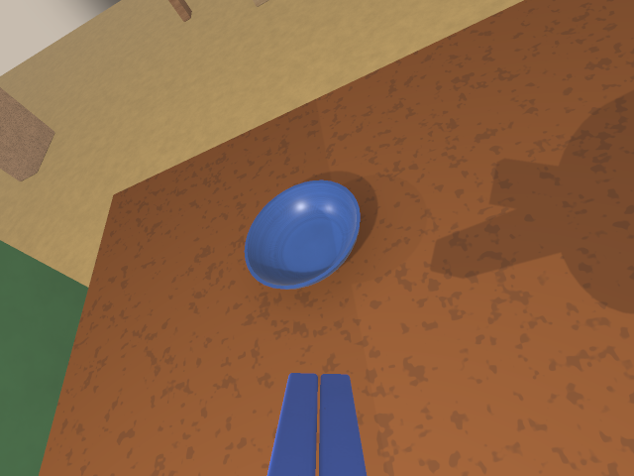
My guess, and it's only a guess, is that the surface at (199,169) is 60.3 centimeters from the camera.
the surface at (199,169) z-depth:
52.4 centimeters
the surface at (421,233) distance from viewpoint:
33.5 centimeters
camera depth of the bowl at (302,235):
38.3 centimeters
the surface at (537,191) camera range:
31.1 centimeters
